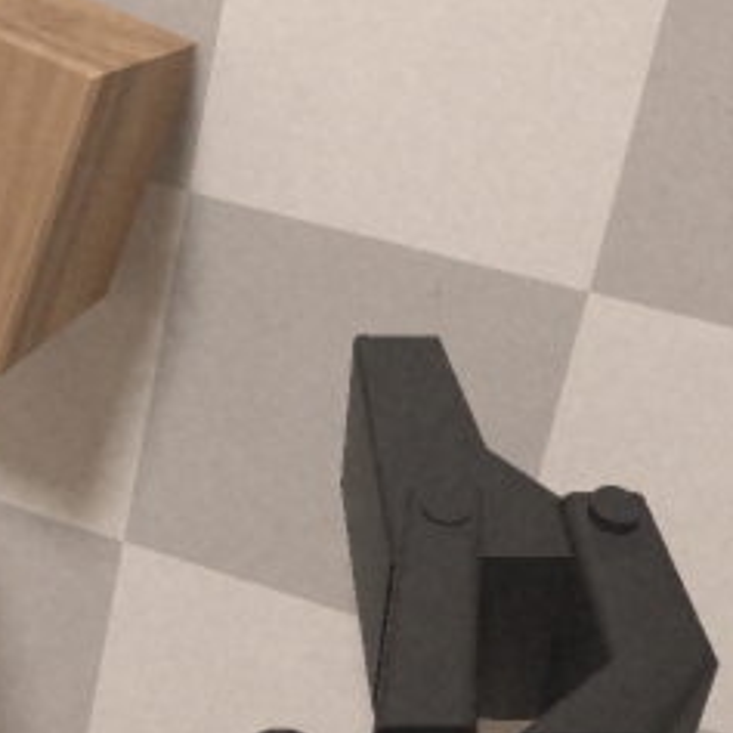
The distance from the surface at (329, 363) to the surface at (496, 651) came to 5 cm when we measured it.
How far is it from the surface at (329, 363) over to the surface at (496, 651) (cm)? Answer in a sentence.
A straight line from the surface at (329, 363) to the surface at (496, 651) would be 5 centimetres long.

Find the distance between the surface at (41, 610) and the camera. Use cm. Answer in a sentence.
The distance from the camera to the surface at (41, 610) is 18.2 centimetres.

